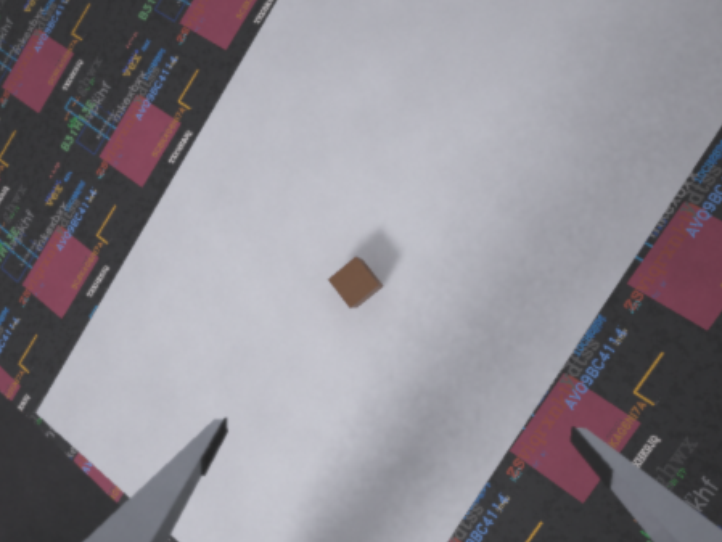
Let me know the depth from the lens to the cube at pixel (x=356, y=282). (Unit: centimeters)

40.5

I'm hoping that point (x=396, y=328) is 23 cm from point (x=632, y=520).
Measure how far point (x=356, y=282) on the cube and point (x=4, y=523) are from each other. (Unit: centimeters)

175.4

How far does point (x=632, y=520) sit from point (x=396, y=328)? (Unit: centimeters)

24.4

